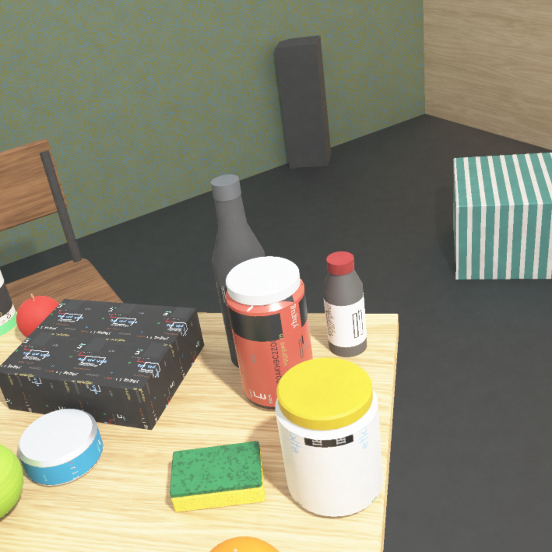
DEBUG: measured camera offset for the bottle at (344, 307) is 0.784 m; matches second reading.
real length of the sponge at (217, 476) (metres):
0.088
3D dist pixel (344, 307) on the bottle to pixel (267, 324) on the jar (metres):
0.127
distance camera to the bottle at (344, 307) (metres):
0.784
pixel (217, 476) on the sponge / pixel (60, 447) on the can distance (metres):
0.172
